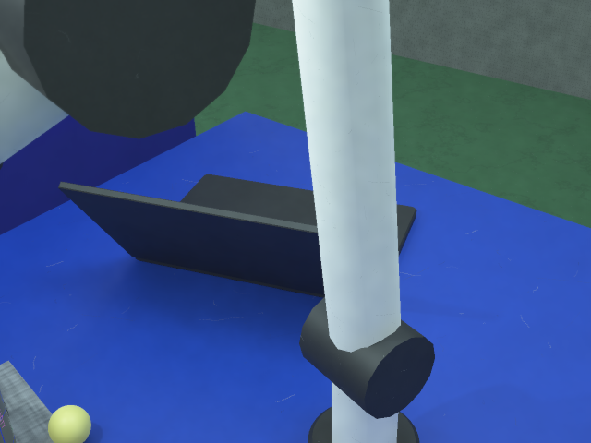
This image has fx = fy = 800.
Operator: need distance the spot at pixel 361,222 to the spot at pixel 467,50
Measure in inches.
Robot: About 126 in.
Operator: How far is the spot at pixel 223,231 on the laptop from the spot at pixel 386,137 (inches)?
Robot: About 13.3 in.
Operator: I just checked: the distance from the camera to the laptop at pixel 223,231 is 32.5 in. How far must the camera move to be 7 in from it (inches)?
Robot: 25.5 in.
